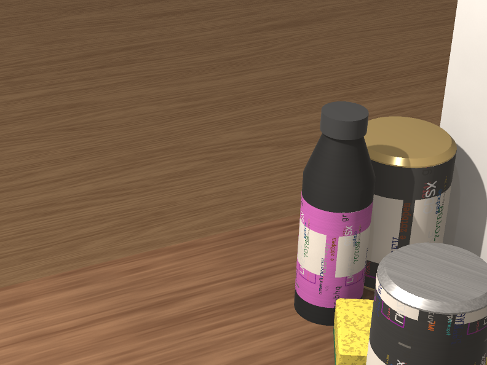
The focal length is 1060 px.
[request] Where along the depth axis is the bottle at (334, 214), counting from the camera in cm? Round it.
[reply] 68 centimetres
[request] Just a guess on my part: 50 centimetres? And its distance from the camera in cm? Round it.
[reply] 68 centimetres
